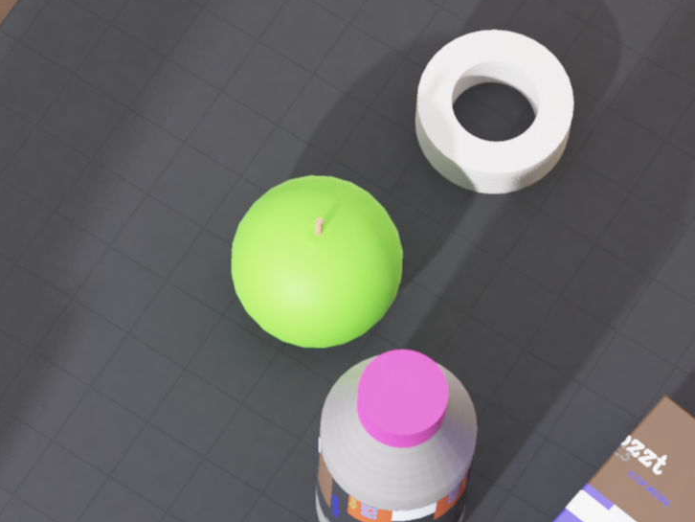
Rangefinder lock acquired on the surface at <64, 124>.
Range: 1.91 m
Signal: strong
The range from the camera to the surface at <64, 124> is 1.91 m.
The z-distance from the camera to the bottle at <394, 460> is 1.75 m.
